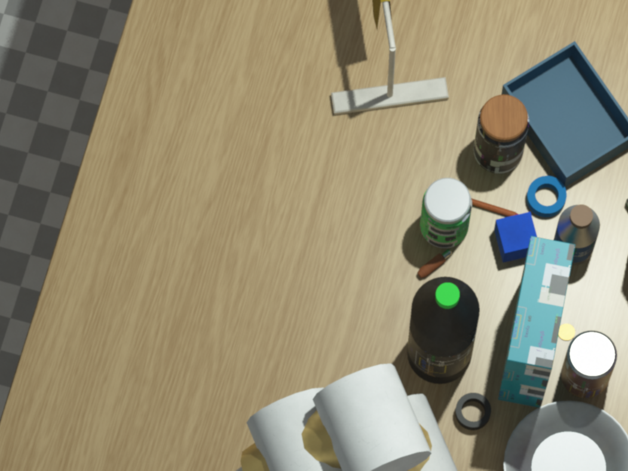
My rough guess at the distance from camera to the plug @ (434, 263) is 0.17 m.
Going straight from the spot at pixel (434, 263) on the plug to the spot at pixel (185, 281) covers 0.34 m.
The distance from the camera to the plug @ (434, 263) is 4.26 m.
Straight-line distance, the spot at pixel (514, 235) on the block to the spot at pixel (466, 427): 0.27 m.
